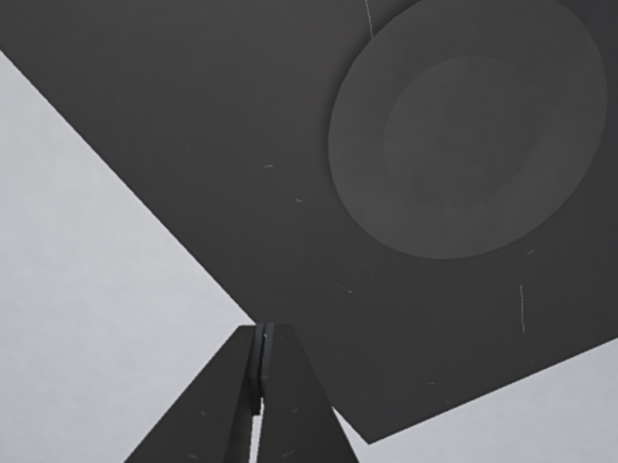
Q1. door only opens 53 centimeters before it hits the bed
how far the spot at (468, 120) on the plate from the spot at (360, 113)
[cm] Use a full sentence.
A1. From the spot at (468, 120) on the plate to the spot at (360, 113) it is 10.6 centimetres.

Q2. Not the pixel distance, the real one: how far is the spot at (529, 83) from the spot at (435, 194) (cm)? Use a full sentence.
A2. Measured in 3D, the distance from the spot at (529, 83) to the spot at (435, 194) is 13.1 centimetres.

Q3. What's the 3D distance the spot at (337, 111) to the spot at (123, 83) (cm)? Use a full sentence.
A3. As the crow flies, the spot at (337, 111) to the spot at (123, 83) is 20 centimetres.

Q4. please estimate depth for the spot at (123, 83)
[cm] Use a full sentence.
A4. Seen from the camera, the spot at (123, 83) lies at a depth of 37.1 centimetres.

